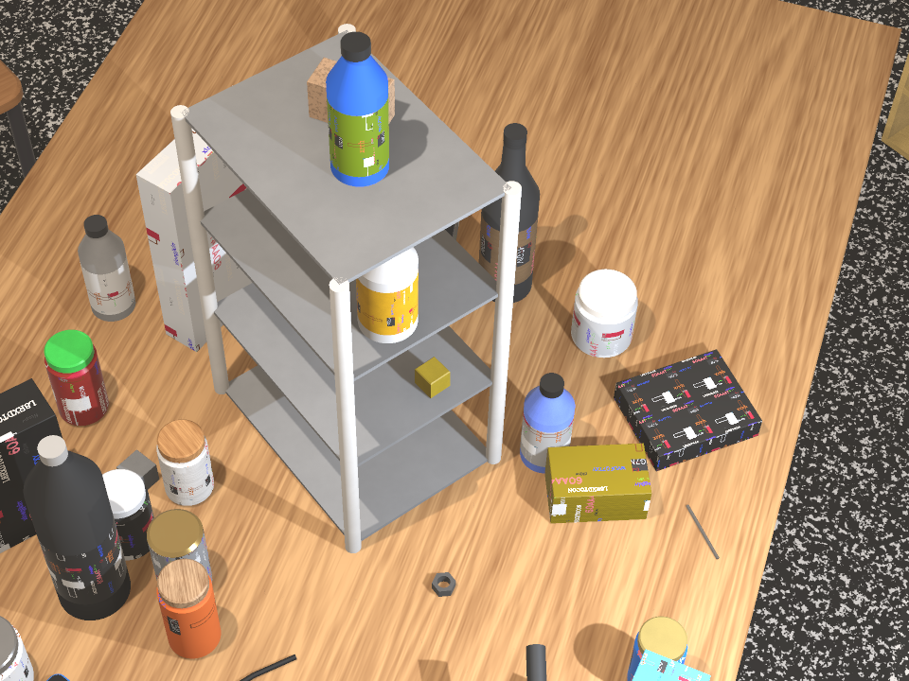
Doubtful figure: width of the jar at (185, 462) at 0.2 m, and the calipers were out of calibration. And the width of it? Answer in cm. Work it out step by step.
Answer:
Distance ≈ 207.5 cm
Opposite edges: (160, 467), (209, 457)
Span in the image = √((209 - 160)² + (467 - 457)²) = 50 px
Focal length ≈ 1690 px
Actual span = distance · span in the image / focal length = 207.5 · 50 / 1690 = 6.1 cm
